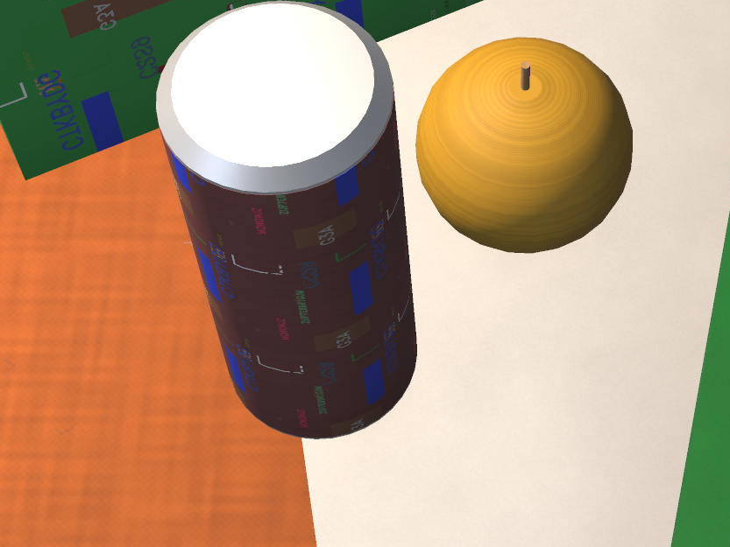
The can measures 52 mm across.
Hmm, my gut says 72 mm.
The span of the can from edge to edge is 52 mm.
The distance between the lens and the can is 406 mm.
